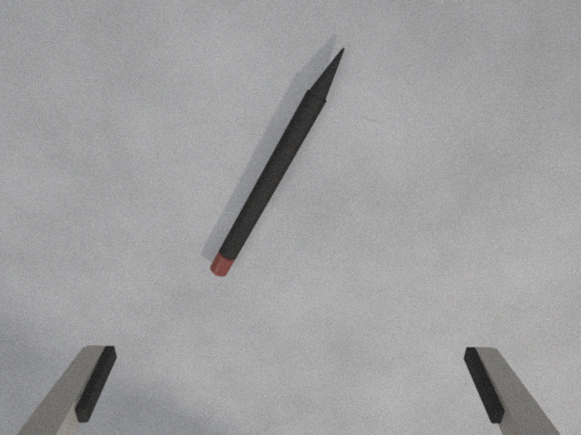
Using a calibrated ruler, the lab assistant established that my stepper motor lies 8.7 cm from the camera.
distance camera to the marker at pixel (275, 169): 24.4 cm
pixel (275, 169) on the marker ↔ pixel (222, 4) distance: 8.1 cm
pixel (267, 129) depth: 24.5 cm
